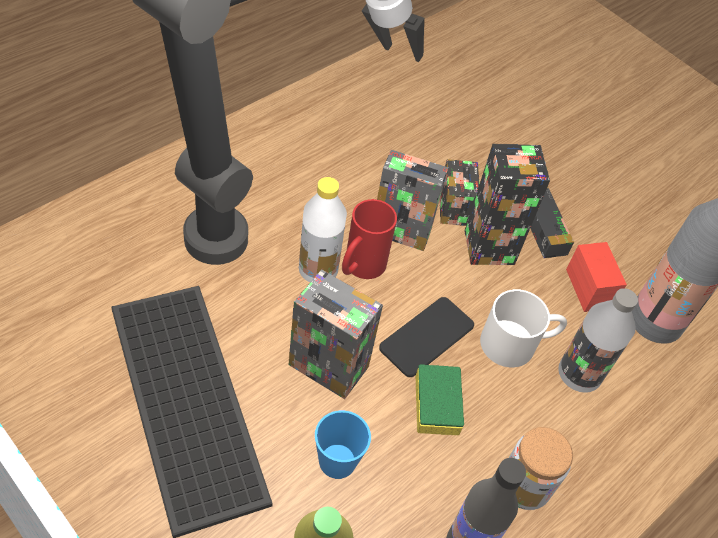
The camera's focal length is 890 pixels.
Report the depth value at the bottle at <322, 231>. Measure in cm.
roughly 126.3 centimetres

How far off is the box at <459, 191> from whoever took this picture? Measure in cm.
roughly 141.3 centimetres

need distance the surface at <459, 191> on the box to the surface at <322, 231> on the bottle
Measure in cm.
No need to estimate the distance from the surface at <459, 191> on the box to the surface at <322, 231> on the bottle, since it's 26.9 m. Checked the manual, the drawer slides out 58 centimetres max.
I think there's been a mix-up: it looks like 26.9 centimetres, not 26.9 m.

